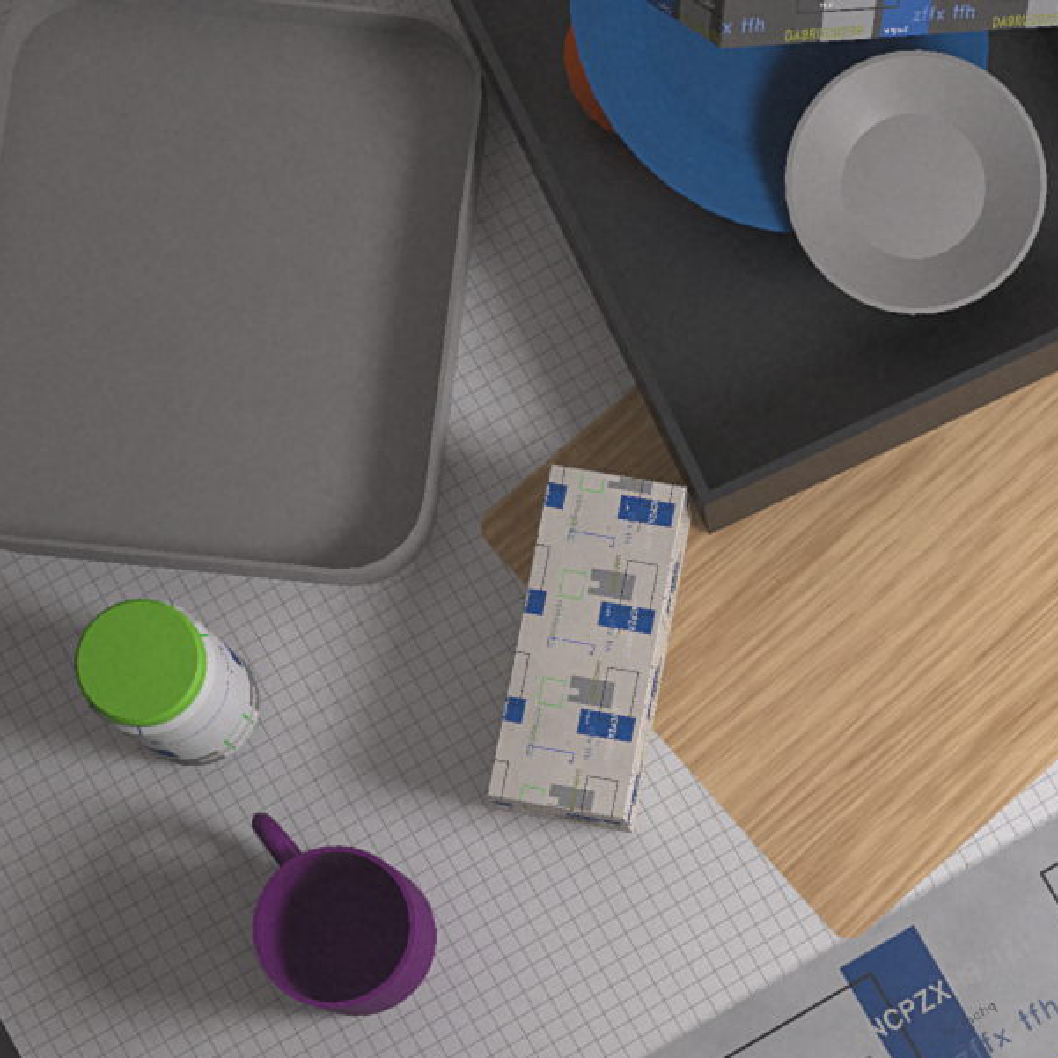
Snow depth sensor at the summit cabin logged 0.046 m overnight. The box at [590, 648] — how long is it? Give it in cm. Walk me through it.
Distance ≈ 159.8 cm
Endpoints: (558, 819), (621, 478)
Size in pixels = √((621 - 558)² + (819 - 478)²) = 347 px
Focal length ≈ 3060 px
Actual size = distance × size in pixels / focal length = 159.8 × 347 / 3060 = 18.1 cm
